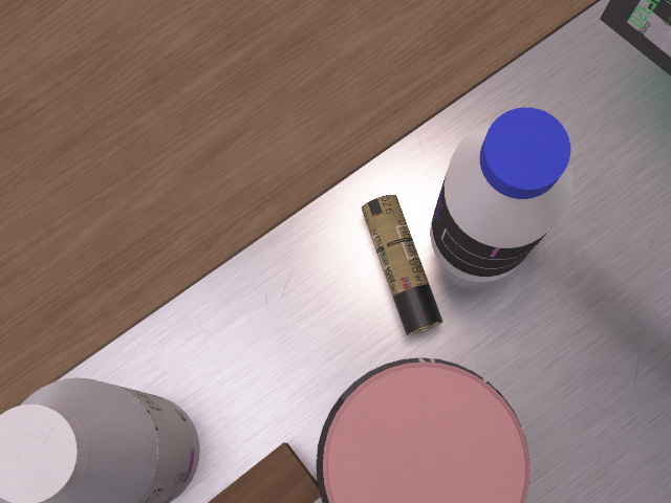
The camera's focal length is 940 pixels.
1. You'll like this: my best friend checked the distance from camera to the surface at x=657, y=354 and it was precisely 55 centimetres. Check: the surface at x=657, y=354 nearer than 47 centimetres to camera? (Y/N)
N
